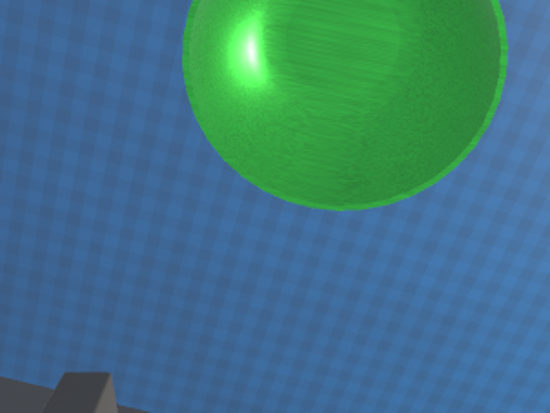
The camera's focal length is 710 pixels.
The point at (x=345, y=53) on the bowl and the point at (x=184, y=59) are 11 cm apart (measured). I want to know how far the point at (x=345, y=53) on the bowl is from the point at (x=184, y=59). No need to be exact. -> 11 cm.
